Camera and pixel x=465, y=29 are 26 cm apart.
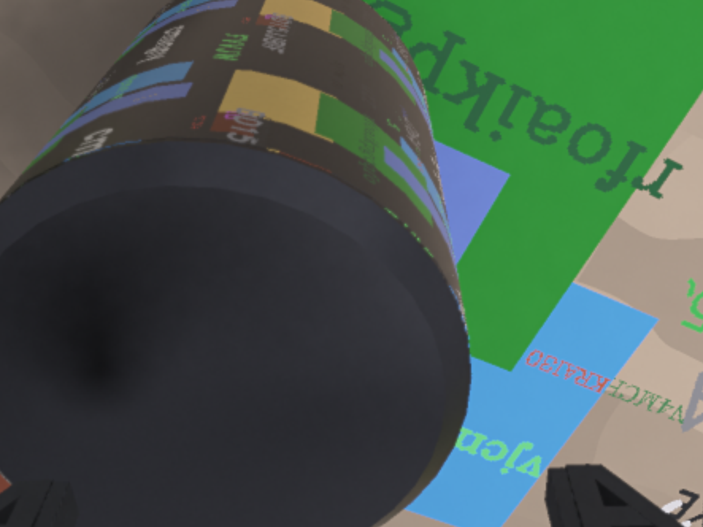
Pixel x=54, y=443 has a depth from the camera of 15.8 cm.
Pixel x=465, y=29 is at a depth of 26 cm.
